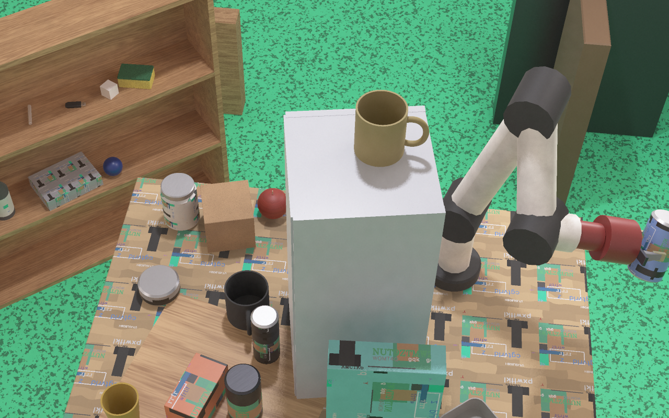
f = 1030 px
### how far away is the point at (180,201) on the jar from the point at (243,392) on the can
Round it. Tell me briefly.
It's about 50 centimeters.

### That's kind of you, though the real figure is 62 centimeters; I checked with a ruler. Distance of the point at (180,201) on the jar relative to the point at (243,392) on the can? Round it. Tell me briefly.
It's 62 centimeters, as stated.

